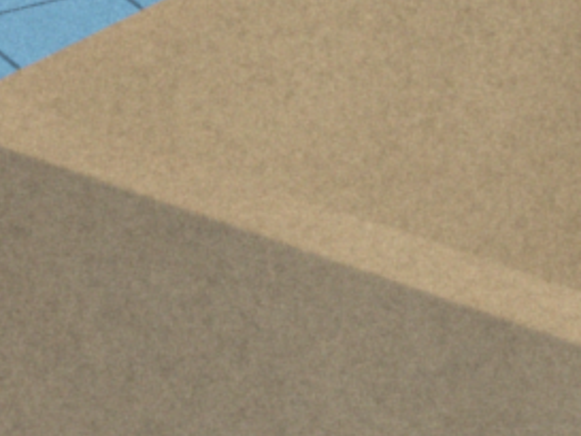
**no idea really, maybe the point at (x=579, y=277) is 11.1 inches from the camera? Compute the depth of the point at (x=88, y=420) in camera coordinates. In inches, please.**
12.1

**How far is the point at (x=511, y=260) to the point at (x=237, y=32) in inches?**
2.2

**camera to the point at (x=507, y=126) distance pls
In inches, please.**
14.3

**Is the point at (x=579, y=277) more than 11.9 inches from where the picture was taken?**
yes

